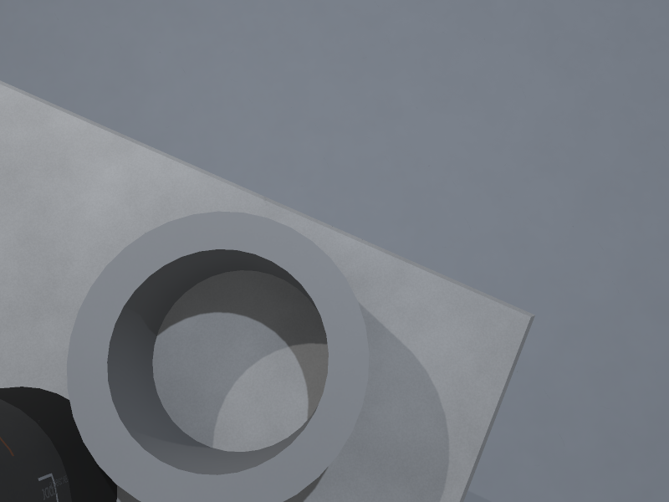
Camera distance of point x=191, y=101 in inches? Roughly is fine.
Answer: 37 inches
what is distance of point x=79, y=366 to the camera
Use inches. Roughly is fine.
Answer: 8 inches
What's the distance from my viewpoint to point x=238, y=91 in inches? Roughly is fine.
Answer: 37 inches
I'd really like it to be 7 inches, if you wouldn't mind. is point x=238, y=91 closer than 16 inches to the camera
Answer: no
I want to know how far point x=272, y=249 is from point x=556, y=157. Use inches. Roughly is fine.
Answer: 32 inches
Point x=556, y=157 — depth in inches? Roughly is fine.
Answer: 36 inches
